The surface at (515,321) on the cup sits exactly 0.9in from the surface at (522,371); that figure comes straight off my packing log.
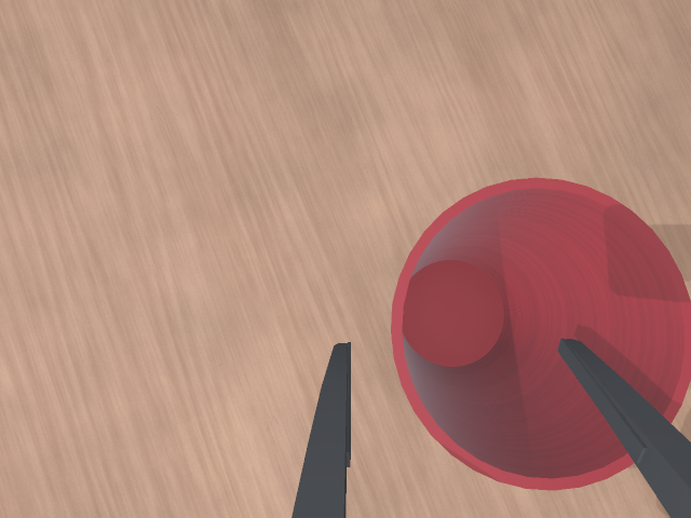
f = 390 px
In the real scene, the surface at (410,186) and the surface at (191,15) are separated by 4.6in, point to point.
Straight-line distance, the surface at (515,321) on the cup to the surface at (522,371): 0.9in.
